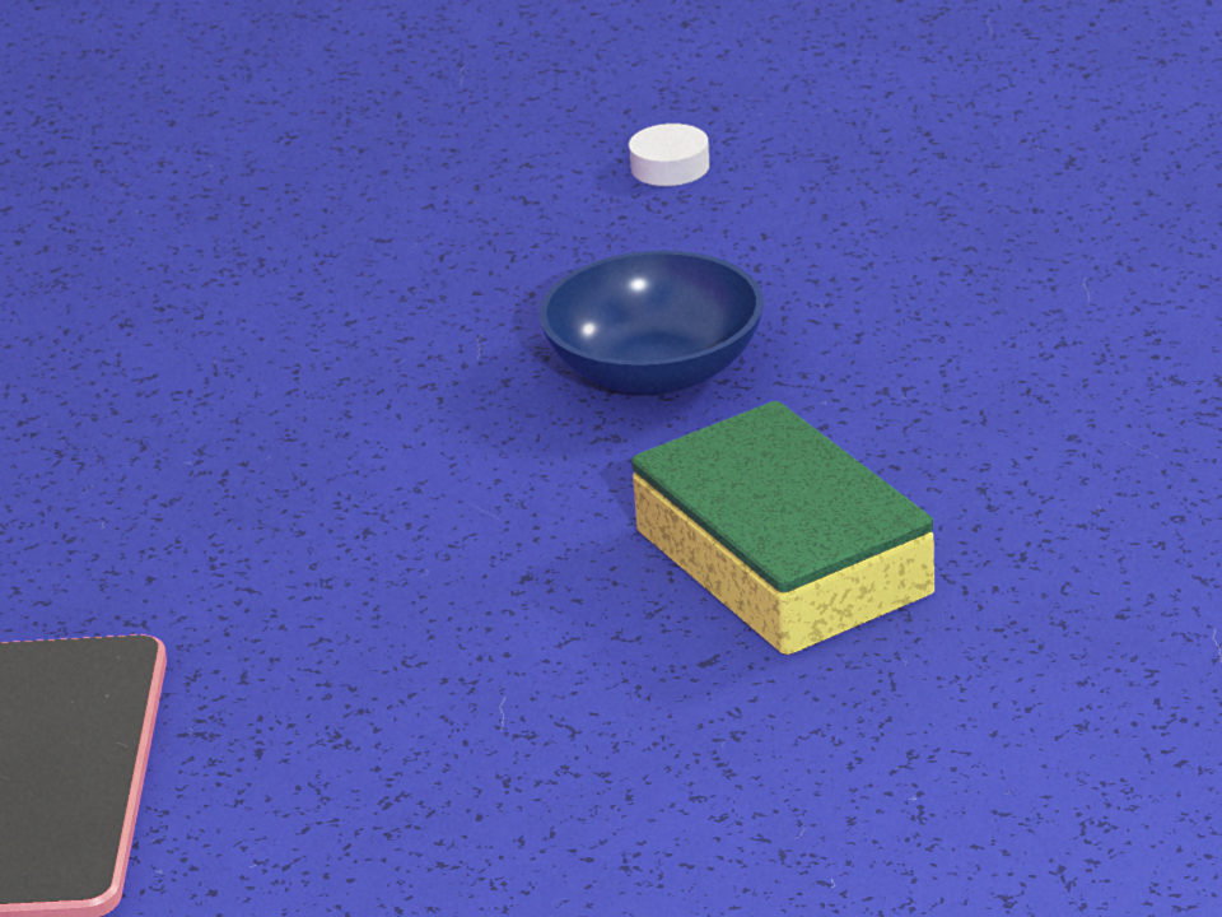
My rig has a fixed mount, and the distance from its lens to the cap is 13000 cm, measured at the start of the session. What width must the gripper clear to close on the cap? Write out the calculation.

13000 cm can't be right, so I'll go by the picture.
Depth ≈ 150.6 cm
Endpoints: (630, 157), (707, 152)
Size in the image = √((707 − 630)² + (157 − 152)²) = 77 px
Focal length ≈ 3410 px
True size = depth × size in the image / focal length = 150.6 × 77 / 3410 = 3.4 cm
